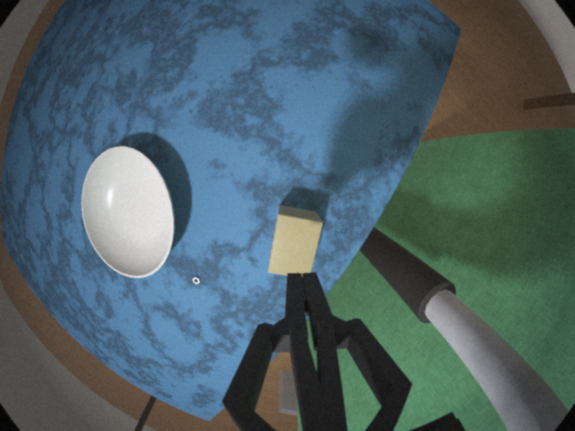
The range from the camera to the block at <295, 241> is 9 in.
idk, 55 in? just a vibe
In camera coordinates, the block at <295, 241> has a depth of 9 in.
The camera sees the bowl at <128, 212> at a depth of 10 in.
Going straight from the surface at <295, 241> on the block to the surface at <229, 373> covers 13 in.
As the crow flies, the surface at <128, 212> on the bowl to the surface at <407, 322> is 26 in.
